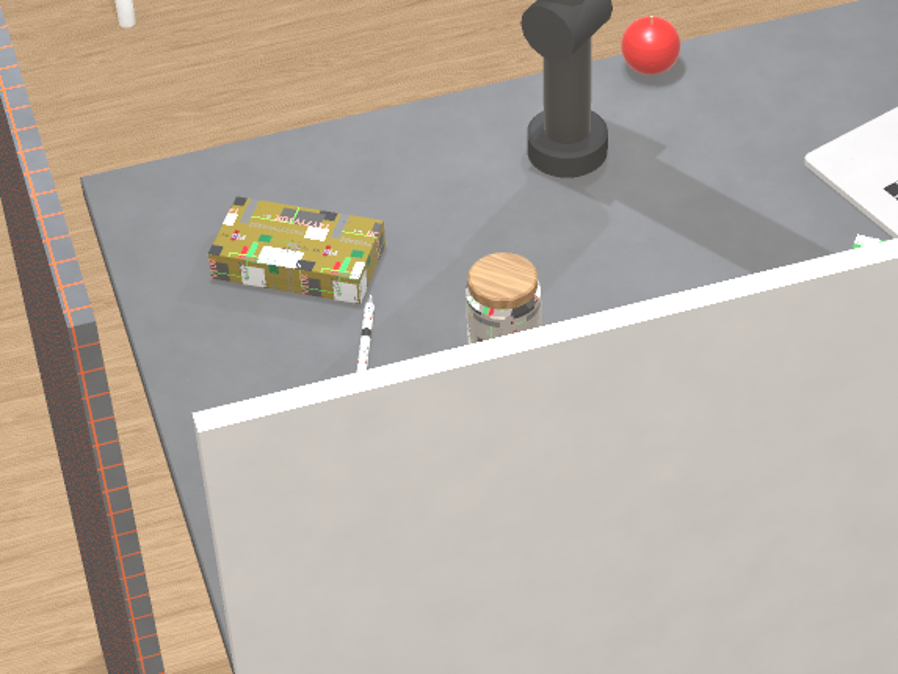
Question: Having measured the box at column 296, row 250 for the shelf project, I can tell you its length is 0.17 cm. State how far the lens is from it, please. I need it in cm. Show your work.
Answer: 0.17 cm can't be right, so I'll go by the picture.
Actual span ≈ 16.8 cm
Edges: (216, 236), (377, 263)
Span in pixels = √((377 - 216)² + (263 - 236)²) = 163 px
Focal length ≈ 2490 px
Depth = focal length · actual span / span in pixels = 2490 · 16.8 / 163 = 256.6 cm
